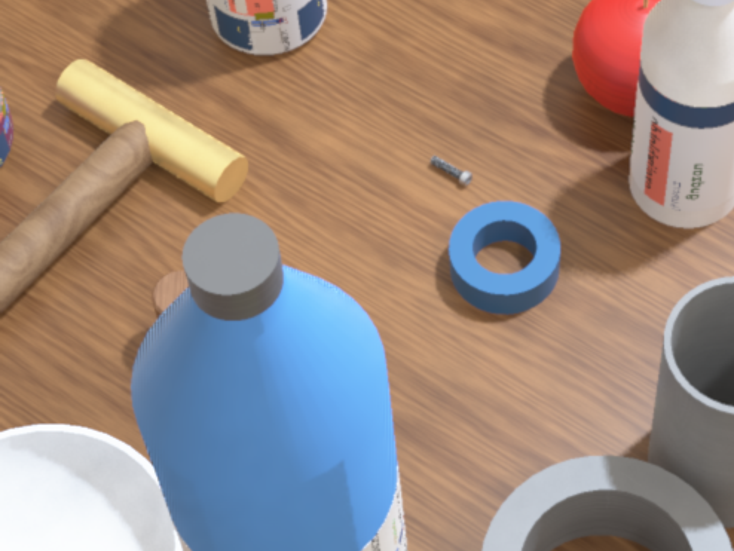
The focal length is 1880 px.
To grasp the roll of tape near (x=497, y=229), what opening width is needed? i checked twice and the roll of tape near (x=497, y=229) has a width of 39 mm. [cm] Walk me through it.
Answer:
True span = 3.9 cm (as stated)
Answer: 3.9 cm
